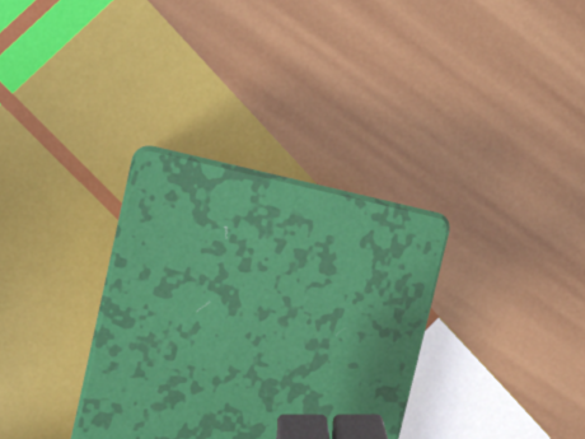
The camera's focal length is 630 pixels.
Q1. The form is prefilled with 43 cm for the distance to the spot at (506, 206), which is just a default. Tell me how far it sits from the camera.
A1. 15.6 cm

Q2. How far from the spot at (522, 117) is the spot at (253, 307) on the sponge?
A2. 8.5 cm

